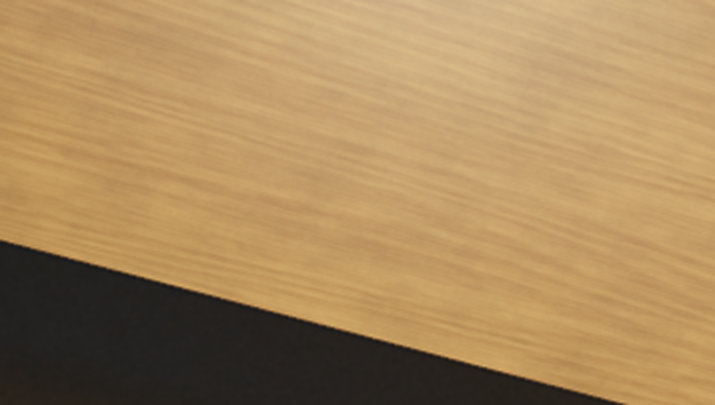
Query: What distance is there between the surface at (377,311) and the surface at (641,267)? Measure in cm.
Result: 17.1
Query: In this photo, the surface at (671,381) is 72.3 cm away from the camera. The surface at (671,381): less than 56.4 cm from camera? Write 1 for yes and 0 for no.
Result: 0
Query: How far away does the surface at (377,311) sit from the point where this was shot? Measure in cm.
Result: 67.8
